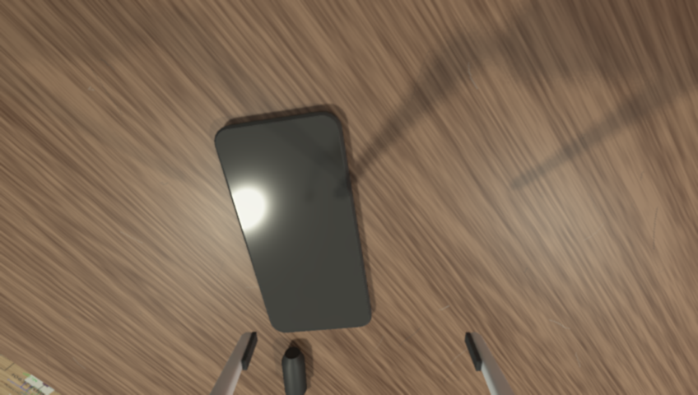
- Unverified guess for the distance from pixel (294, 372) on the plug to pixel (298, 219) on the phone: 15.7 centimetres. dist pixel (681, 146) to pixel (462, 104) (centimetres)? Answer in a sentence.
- It's about 12 centimetres.
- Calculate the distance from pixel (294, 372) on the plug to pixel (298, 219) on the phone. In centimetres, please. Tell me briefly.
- ~11.9 centimetres
